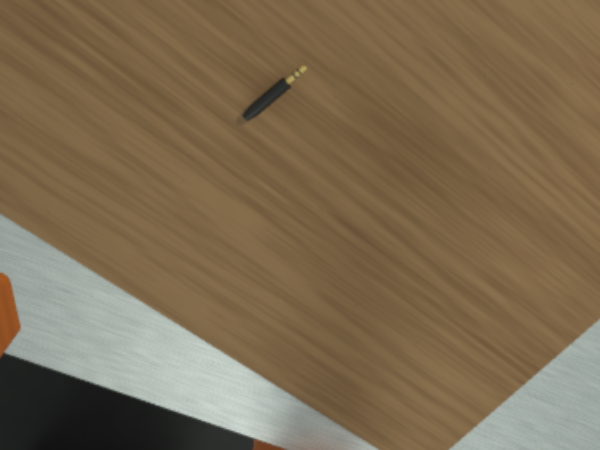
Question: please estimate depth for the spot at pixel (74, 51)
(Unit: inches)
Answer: 14

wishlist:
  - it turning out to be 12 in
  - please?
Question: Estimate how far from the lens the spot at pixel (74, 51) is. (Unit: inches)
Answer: 14

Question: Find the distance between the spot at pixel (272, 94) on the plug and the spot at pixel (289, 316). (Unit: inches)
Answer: 6

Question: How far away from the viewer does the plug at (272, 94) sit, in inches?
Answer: 14

